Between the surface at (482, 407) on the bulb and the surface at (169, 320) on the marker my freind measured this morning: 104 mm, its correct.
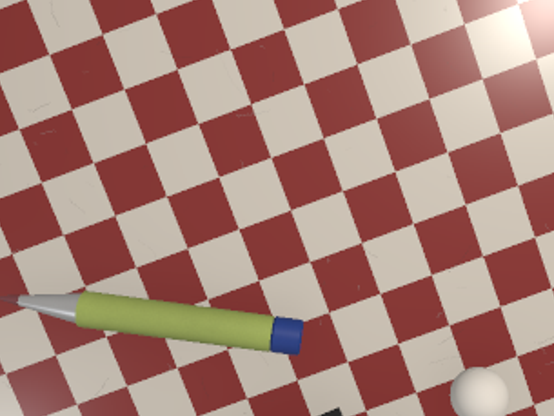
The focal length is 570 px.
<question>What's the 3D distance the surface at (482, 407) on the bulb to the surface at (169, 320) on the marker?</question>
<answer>104 mm</answer>
